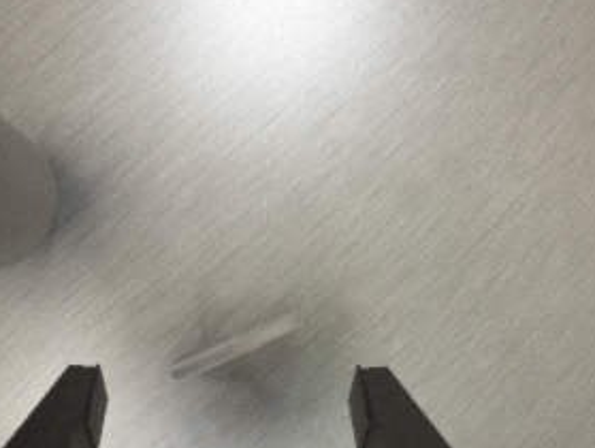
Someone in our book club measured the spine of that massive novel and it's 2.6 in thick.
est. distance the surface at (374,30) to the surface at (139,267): 4.3 in.
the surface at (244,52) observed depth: 6.8 in.
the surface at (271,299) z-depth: 6.8 in.
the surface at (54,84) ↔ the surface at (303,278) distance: 4.1 in.
